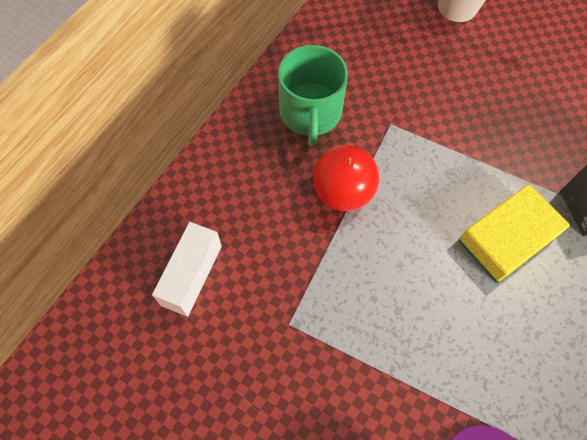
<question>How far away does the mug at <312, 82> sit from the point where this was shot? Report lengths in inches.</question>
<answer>29.5 inches</answer>
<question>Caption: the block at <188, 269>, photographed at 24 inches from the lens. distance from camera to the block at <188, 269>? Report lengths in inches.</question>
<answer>24 inches</answer>
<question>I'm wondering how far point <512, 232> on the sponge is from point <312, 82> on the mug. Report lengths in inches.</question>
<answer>13 inches</answer>
